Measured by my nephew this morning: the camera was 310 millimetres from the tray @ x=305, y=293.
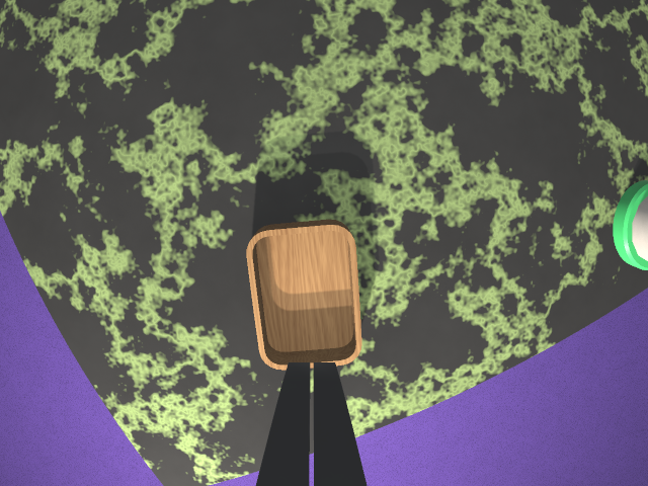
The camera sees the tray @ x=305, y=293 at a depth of 310 millimetres.
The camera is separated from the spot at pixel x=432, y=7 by 275 millimetres.
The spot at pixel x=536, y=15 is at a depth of 276 millimetres.
